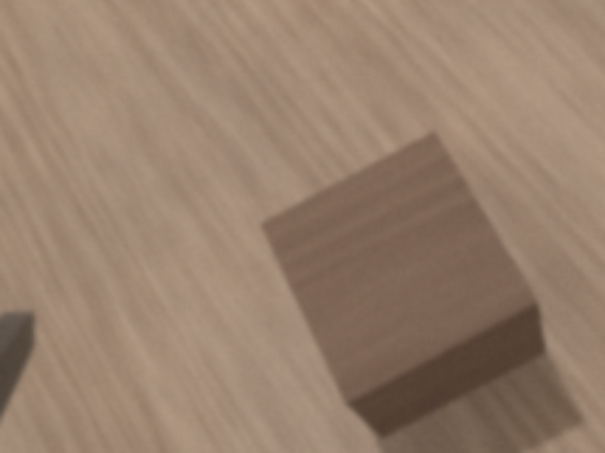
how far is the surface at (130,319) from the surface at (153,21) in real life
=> Straight line: 7.9 centimetres.
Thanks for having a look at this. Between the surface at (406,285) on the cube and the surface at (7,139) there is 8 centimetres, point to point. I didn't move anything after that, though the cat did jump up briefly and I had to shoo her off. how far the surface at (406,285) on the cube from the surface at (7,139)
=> That's given as 8 centimetres.
